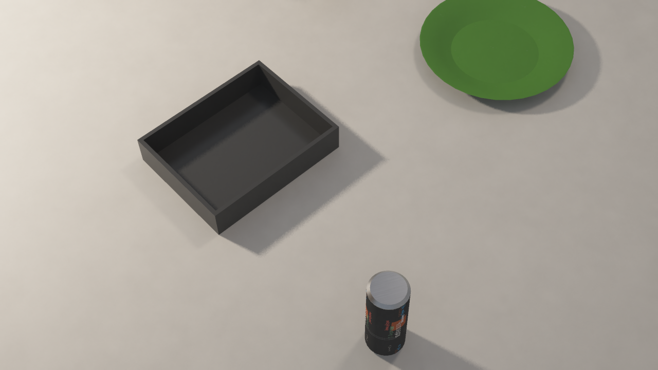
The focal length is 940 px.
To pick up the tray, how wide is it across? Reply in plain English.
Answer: The physical width of the tray comes out to 23.9 cm.
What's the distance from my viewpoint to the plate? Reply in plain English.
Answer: The distance between the lens and the plate is 152.3 cm.
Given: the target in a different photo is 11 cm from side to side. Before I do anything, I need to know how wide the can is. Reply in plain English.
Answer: The can measures 5.1 cm across.
